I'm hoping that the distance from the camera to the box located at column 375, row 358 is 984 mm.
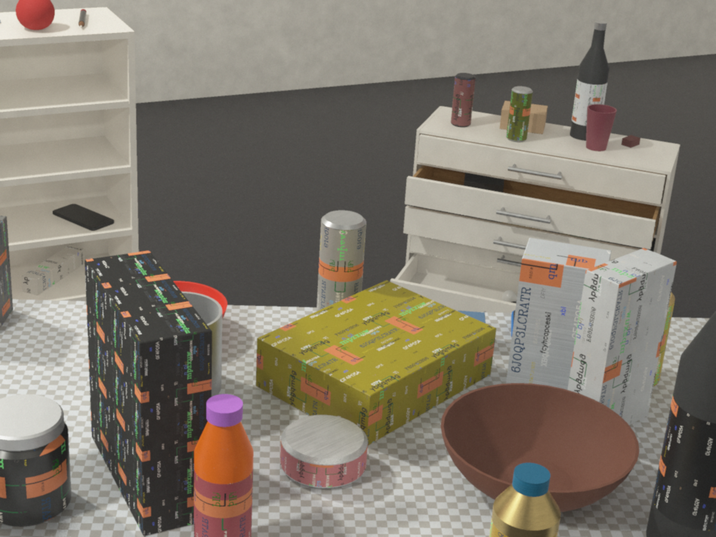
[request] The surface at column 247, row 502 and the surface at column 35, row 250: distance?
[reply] About 2014 mm, straight-line.
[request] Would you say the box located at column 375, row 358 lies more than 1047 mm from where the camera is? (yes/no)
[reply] yes
